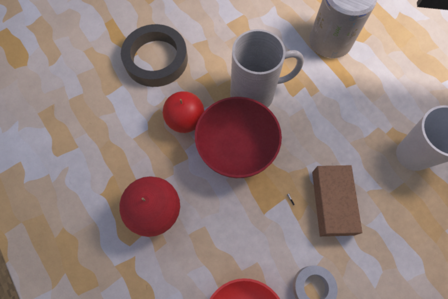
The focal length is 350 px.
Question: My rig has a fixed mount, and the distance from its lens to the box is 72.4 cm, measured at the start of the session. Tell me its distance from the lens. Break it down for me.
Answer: Distance from the camera ≈ 72.4 cm (from the question)
There's nothing to calculate: the depth is 72.4 cm.
